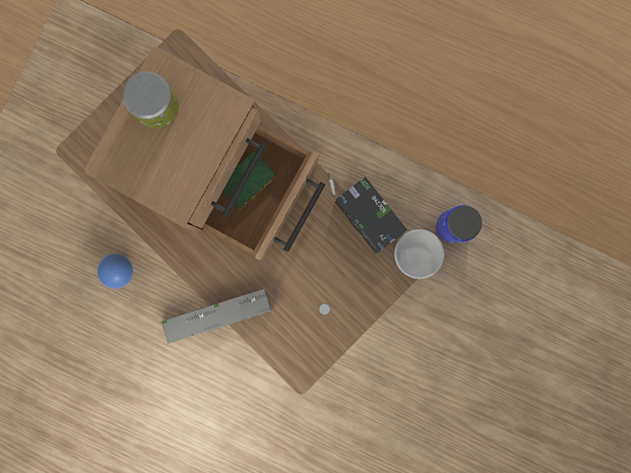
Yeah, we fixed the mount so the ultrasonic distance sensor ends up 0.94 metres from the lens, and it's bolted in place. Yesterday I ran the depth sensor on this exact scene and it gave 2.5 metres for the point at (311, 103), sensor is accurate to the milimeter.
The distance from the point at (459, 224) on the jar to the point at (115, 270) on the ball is 0.64 metres.
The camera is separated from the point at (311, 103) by 2.5 metres.
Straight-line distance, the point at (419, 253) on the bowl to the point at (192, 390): 0.51 metres.
